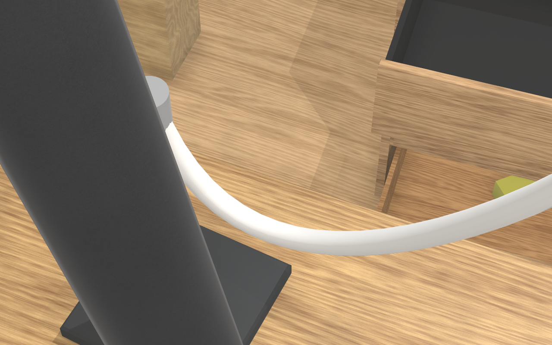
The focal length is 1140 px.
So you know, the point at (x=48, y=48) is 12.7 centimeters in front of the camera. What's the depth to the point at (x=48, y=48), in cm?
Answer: It's 12.7 centimeters away.
